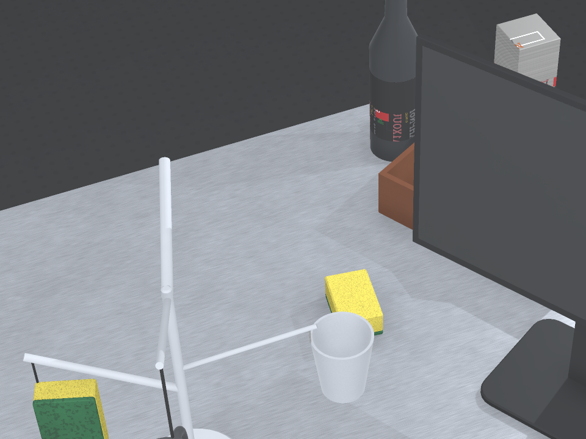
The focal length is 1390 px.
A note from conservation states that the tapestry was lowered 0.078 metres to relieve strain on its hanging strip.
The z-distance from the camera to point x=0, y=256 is 2 metres.
